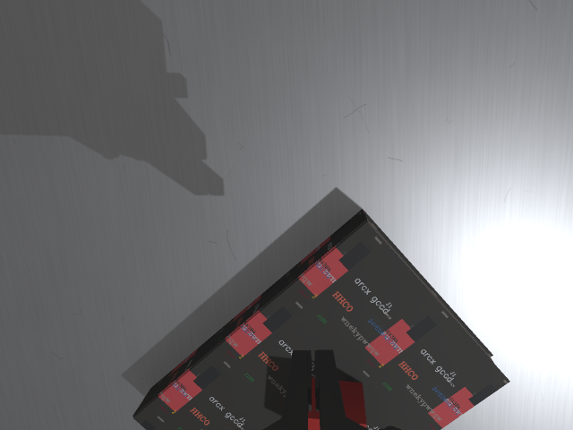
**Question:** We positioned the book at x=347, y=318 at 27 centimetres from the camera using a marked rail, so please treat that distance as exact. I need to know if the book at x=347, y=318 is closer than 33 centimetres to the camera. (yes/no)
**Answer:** yes

